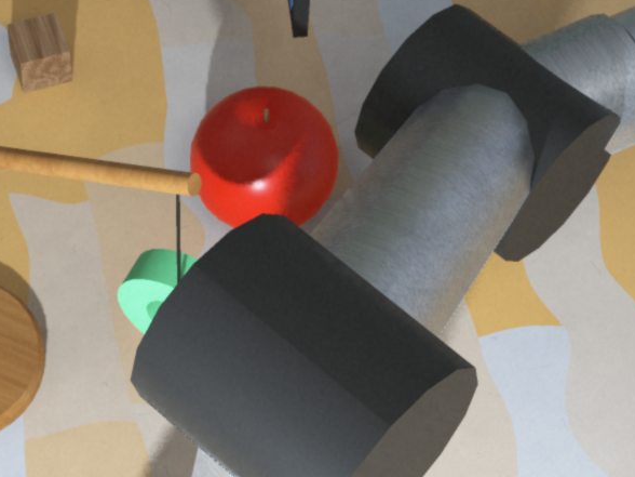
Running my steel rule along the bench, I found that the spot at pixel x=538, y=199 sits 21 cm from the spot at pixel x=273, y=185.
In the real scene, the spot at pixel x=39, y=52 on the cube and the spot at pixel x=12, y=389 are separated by 17 cm, point to point.
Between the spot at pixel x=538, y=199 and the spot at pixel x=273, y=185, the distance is 21 cm.
